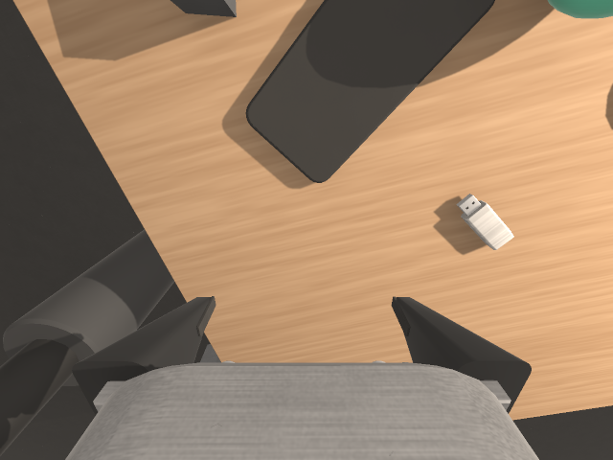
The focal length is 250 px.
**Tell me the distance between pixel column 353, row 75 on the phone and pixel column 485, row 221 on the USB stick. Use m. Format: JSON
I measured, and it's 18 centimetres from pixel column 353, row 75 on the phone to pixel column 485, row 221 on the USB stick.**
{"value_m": 0.18}

